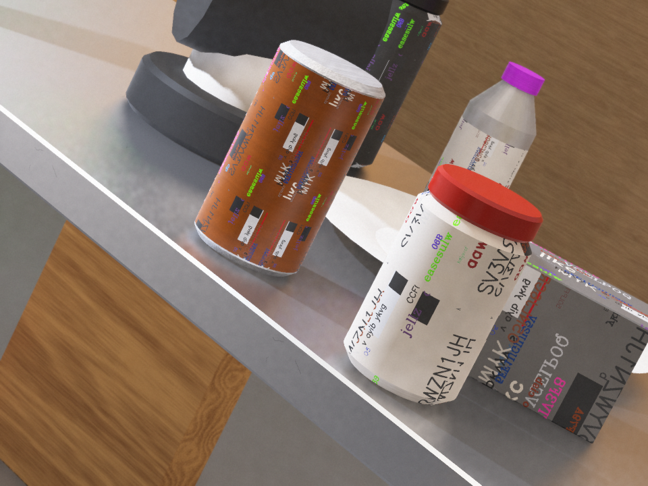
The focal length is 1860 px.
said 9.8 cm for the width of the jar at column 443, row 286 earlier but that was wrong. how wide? Looks like 6.5 cm.
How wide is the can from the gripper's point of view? About 6.5 cm across.
